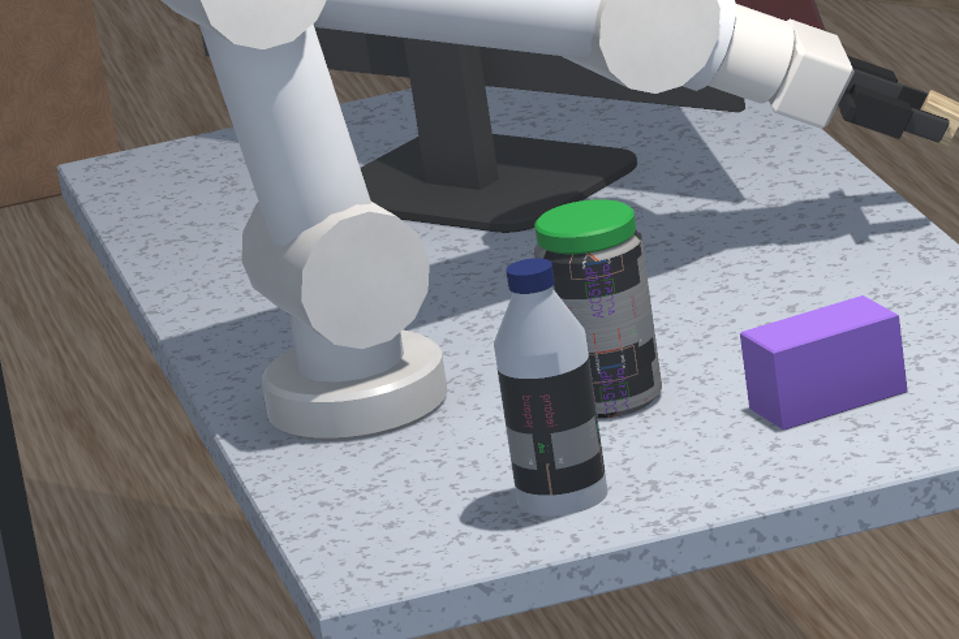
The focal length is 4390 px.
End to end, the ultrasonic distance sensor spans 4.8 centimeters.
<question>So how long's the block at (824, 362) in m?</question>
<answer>0.11 metres.</answer>
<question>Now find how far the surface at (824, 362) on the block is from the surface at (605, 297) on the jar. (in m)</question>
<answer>0.16 metres.</answer>
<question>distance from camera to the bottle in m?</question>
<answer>2.84 metres.</answer>
